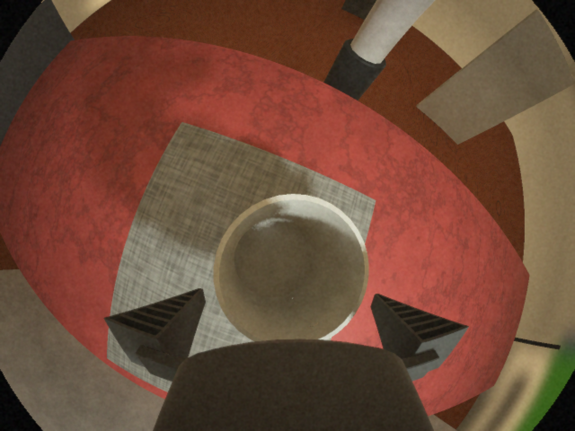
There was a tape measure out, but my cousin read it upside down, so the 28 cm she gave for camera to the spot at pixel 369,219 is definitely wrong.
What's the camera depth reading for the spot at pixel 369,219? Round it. I'd estimate 24 cm.
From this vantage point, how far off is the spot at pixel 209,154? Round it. Close to 21 cm.
